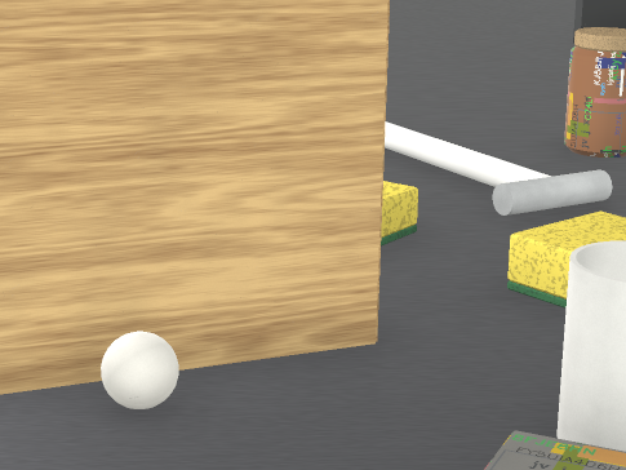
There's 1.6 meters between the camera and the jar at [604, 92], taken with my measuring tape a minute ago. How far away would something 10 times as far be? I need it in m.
16
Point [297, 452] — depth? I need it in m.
0.862
